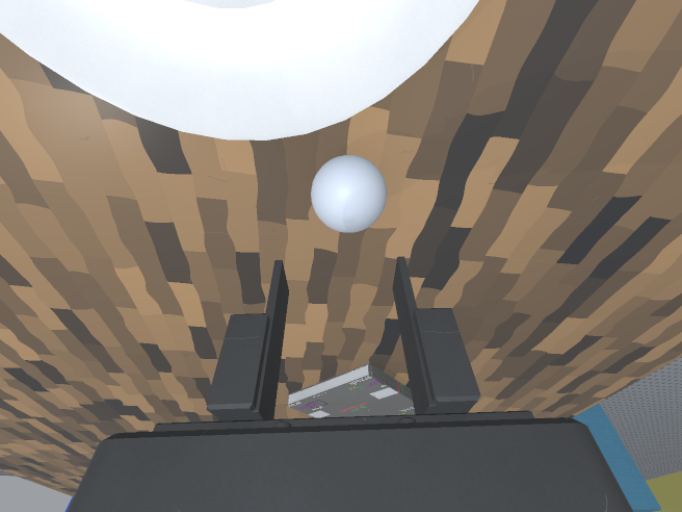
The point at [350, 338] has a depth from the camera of 12.5 inches.
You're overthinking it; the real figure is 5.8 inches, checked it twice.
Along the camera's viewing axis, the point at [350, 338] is 5.8 inches out.
